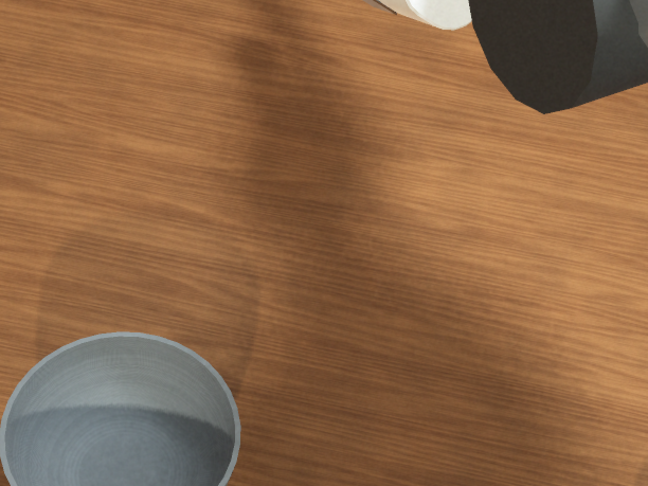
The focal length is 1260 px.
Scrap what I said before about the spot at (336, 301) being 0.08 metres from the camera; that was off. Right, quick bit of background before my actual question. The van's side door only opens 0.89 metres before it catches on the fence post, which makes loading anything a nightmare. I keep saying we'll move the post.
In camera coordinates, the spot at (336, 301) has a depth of 0.79 metres.
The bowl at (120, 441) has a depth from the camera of 0.71 metres.
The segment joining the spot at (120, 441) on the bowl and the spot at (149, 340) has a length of 0.06 metres.
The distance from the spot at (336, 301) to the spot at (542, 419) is 0.15 metres.
